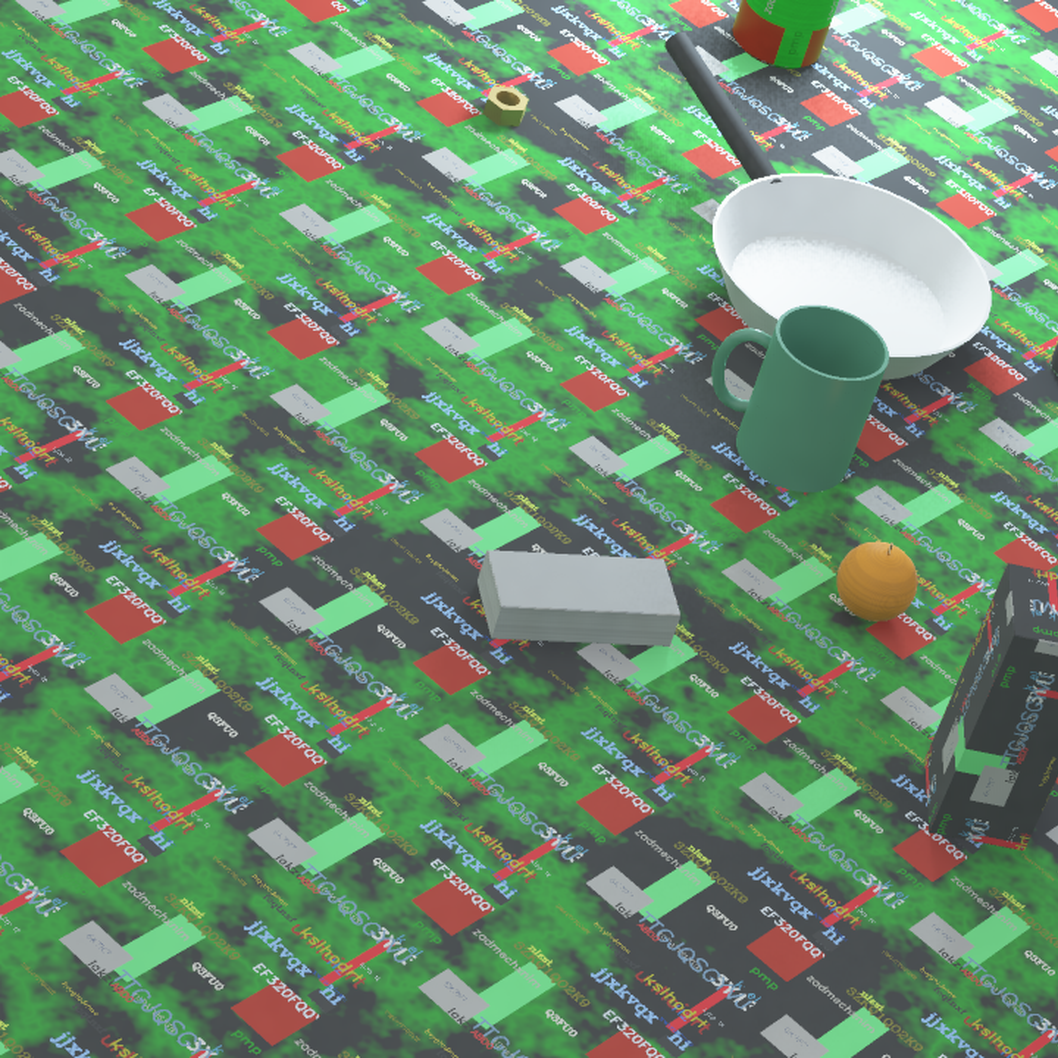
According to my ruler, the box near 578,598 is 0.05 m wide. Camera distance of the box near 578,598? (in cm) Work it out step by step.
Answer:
Actual span ≈ 5.0 cm (from the question)
Opposite edges: (577, 640), (580, 555)
Apparent span = √((580 - 577)² + (640 - 555)²) = 85 px
Focal length ≈ 3850 px
Distance = focal length × actual span / apparent span = 3850 × 5.0 / 85 = 226.5 cm
